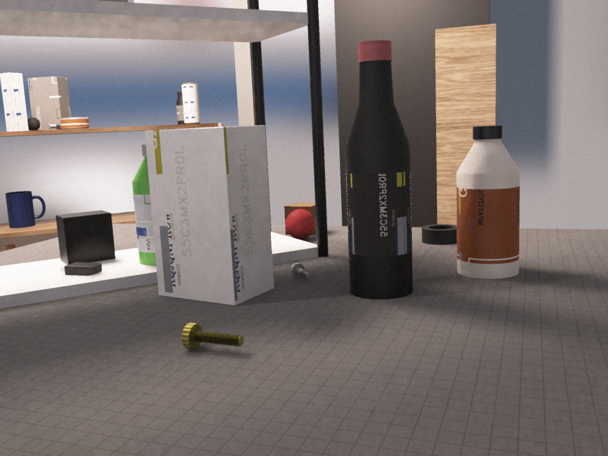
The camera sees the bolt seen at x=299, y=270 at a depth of 0.658 m.
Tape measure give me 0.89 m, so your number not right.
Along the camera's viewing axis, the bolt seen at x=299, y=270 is 0.89 m out.
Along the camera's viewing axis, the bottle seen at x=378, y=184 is 0.745 m out.
